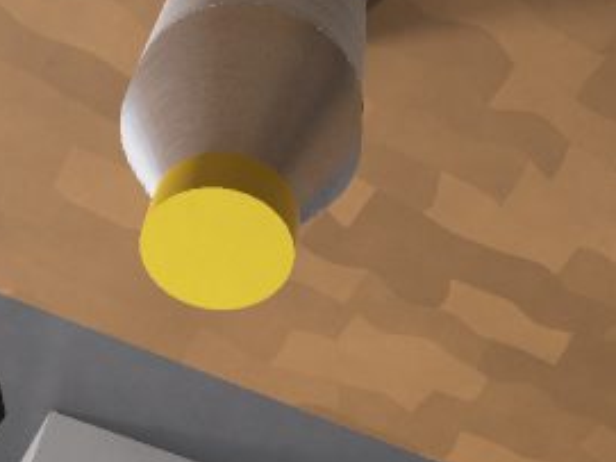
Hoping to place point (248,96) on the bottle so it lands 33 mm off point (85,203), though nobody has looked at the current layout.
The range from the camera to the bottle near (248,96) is 221 mm.
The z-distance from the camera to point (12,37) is 345 mm.
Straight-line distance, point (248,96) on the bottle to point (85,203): 174 mm.
